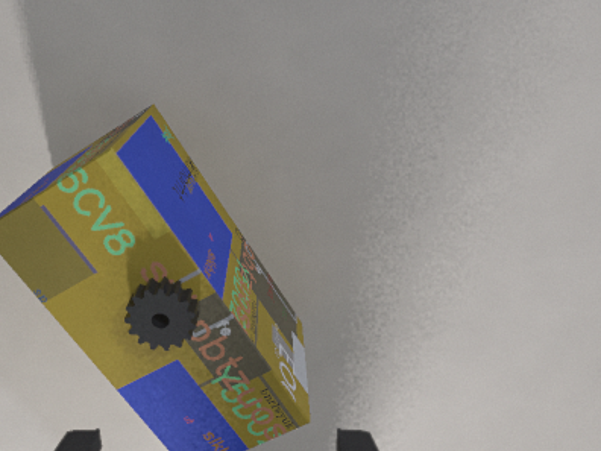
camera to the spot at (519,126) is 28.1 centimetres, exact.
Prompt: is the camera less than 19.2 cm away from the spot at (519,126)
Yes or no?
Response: no

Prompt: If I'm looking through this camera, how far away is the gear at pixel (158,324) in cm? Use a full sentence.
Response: Relative to the camera, the gear at pixel (158,324) sits at a depth of 21.7 cm.

